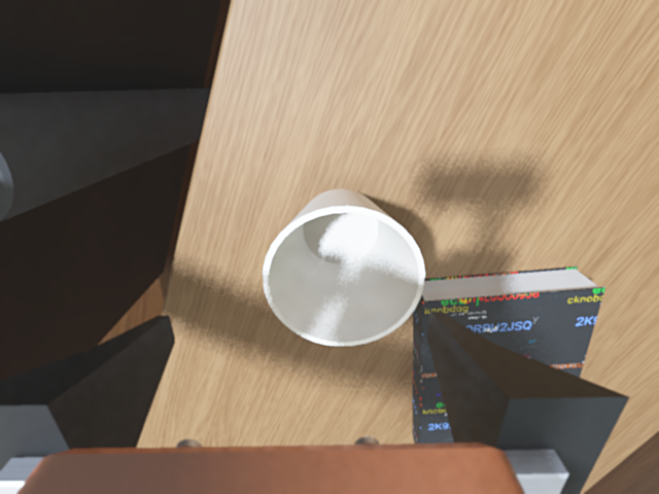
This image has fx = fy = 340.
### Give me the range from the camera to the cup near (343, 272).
269 mm

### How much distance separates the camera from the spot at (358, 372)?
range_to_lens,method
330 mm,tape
330 mm

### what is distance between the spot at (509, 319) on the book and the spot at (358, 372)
144 mm

